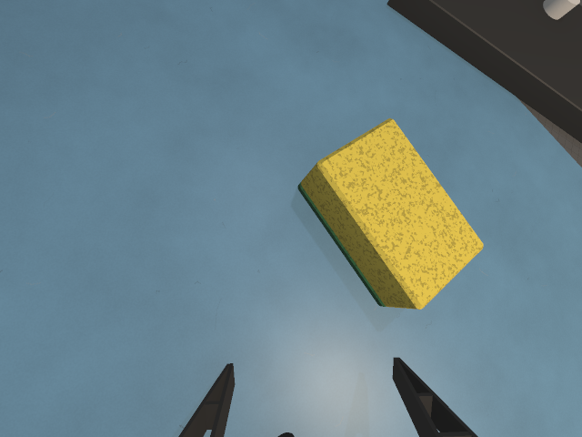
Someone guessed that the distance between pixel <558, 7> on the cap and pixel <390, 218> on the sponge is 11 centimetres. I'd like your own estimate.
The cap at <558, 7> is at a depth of 25 centimetres.
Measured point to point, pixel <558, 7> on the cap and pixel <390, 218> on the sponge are 27 centimetres apart.
